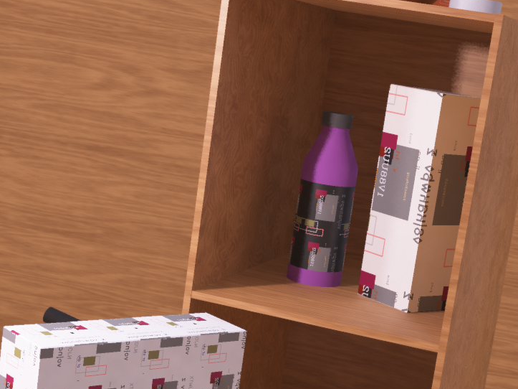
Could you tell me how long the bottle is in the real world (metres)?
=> approx. 0.167 meters
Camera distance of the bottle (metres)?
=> approx. 1.087 meters
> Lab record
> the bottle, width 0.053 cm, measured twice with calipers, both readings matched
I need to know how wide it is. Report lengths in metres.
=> I think there's been a mix-up: it looks like 0.053 meters, not 0.053 cm.
